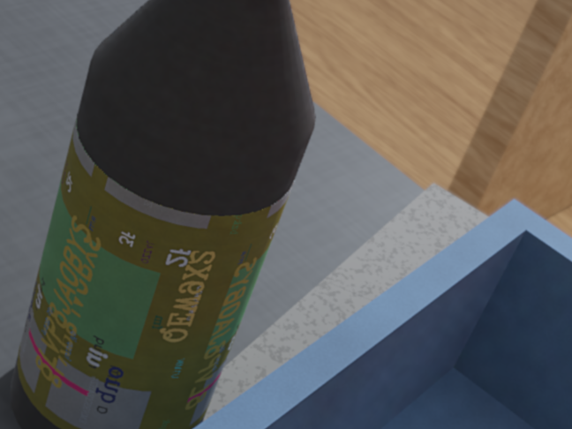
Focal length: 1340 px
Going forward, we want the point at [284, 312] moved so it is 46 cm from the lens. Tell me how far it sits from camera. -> About 53 cm.
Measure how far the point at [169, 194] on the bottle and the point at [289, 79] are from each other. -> About 5 cm.
